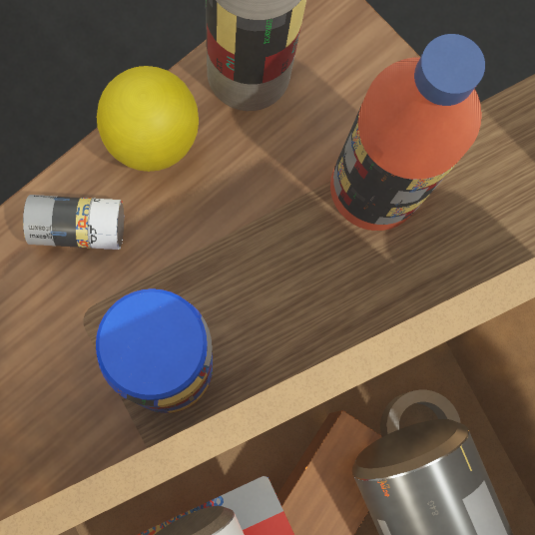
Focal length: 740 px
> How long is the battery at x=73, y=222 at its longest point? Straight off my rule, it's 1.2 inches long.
1.2 inches
